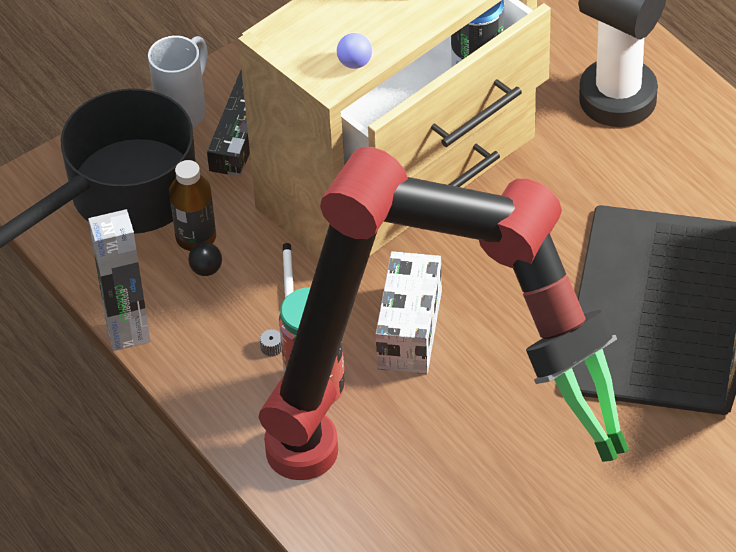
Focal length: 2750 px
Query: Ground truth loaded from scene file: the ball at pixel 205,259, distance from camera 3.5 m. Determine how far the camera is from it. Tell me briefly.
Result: Using the given value, 3.5 m.
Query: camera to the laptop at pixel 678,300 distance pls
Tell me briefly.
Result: 3.46 m from the camera.
